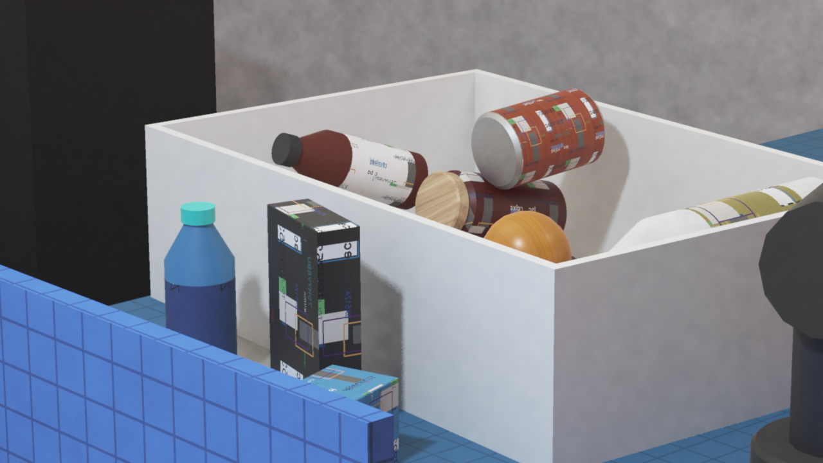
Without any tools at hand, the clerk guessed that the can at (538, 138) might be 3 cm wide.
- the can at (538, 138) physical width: 7 cm
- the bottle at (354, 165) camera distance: 239 cm
